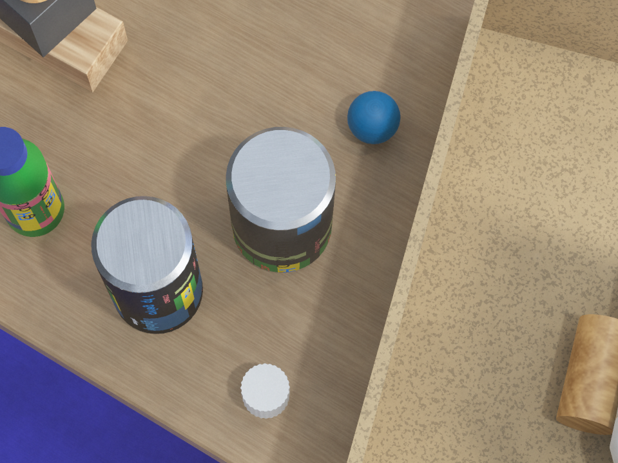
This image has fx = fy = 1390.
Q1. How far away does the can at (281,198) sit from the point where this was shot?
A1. 92.5 cm

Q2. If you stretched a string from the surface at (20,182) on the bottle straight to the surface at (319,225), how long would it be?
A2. 20.5 cm

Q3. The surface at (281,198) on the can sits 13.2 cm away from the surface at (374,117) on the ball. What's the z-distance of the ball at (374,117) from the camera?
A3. 102 cm

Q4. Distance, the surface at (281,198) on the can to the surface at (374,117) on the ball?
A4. 13.2 cm

